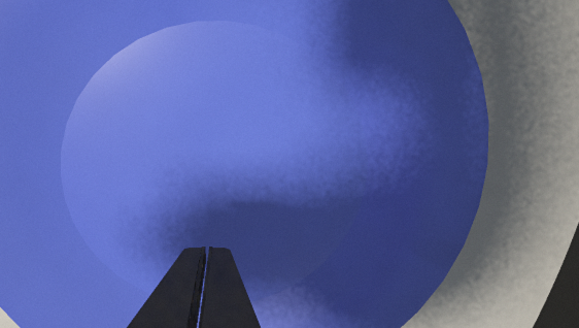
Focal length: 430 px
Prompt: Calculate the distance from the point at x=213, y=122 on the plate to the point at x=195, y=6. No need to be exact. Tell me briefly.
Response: Somewhere around 4cm.

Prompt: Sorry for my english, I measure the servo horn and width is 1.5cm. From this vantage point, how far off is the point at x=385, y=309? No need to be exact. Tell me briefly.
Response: 17cm.

